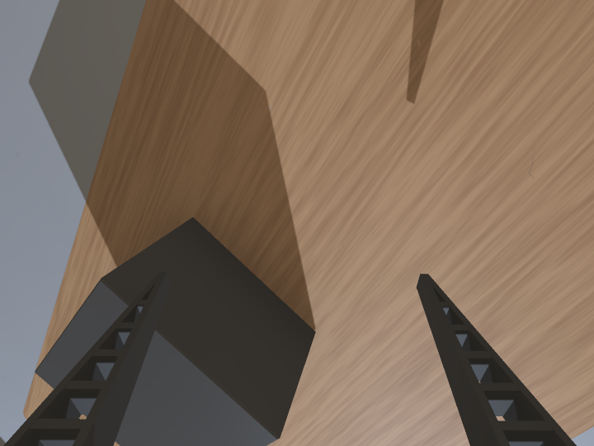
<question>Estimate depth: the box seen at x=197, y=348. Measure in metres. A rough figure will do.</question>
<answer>0.16 meters</answer>
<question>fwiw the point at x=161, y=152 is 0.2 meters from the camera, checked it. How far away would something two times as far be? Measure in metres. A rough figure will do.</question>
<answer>0.4 meters</answer>
